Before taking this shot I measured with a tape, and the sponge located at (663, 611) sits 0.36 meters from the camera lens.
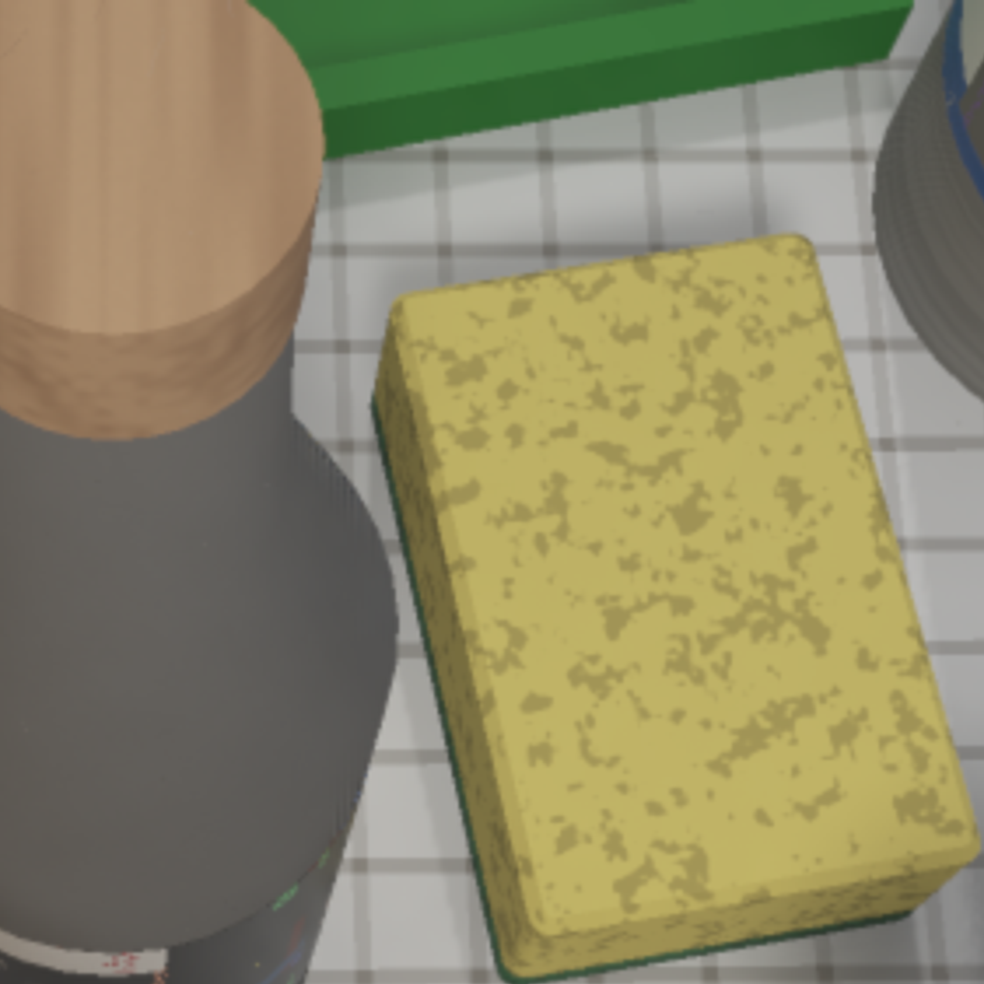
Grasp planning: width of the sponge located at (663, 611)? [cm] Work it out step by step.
Depth ~ 36.0 cm (your figure)
Edge pixels: (429, 656), (897, 551)
Size in the image = sqrt((897 - 429)**2 + (656 - 551)**2) = 480 px
Focal length ~ 2620 px
Actual size = depth * size in the image / focal length = 36.0 * 480 / 2620 = 6.6 cm
